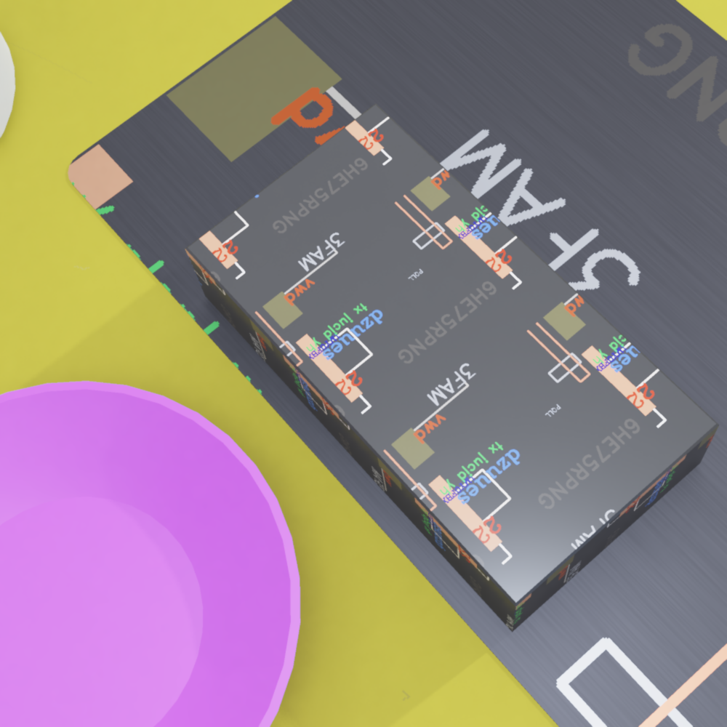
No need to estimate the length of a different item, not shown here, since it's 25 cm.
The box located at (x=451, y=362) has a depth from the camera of 42 cm.
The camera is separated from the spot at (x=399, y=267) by 43 cm.
